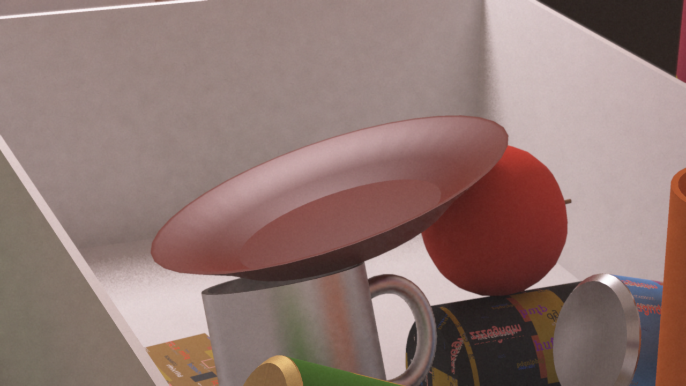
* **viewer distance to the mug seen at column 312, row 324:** 83 centimetres
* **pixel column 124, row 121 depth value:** 119 centimetres
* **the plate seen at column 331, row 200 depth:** 96 centimetres
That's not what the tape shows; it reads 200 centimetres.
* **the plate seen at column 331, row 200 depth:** 200 centimetres
